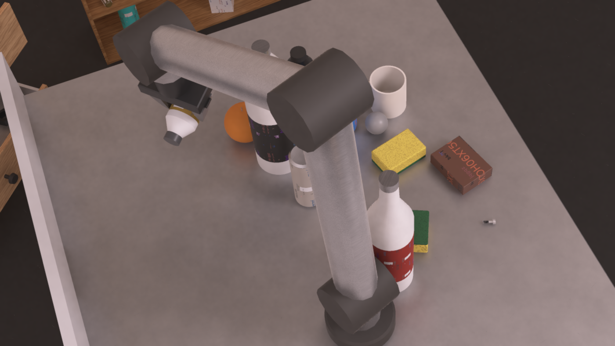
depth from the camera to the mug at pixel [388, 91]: 193 cm.
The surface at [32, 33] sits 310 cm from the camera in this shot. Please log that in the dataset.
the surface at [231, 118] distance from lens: 194 cm.
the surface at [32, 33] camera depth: 310 cm.
